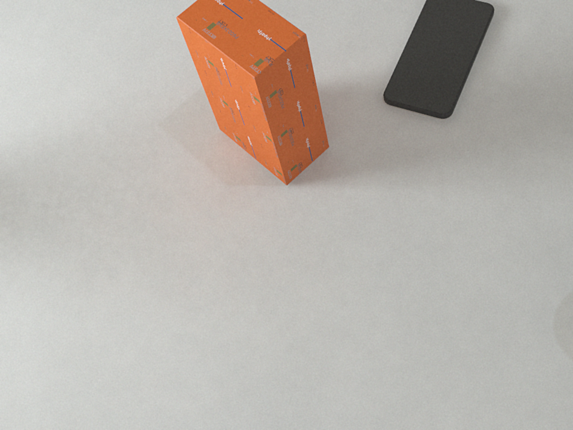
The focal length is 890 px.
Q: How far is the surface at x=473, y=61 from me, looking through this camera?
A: 947 millimeters
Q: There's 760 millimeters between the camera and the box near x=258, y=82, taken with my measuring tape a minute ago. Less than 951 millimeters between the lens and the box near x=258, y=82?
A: Yep
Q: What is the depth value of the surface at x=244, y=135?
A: 900 millimeters
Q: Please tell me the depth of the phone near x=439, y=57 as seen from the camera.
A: 948 millimeters
